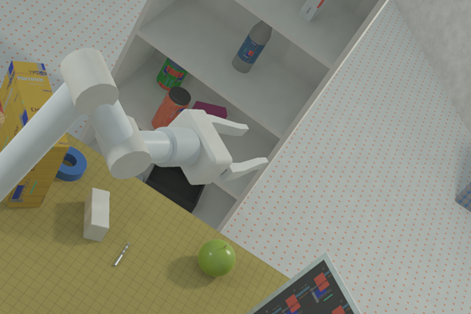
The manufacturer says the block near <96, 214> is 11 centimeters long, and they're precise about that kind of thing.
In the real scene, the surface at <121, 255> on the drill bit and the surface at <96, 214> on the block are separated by 10 centimeters, point to point.
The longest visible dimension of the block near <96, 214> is 11 centimeters.
